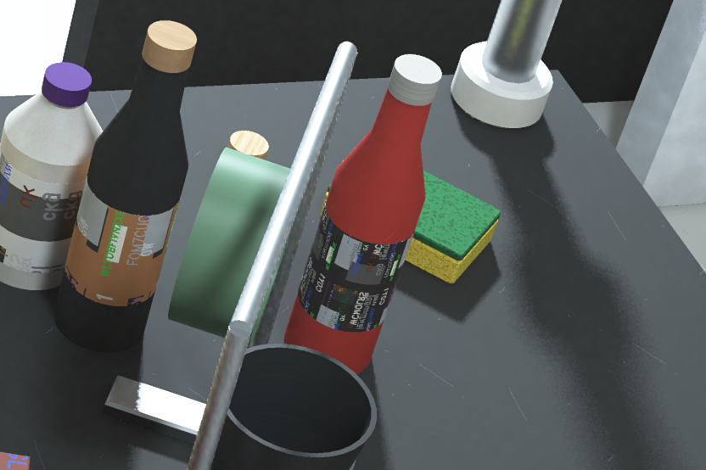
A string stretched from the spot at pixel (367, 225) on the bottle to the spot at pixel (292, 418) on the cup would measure 27 cm.
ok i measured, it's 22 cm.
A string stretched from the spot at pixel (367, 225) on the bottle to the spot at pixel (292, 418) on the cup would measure 22 cm.
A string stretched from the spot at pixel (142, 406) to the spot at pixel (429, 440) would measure 16 cm.
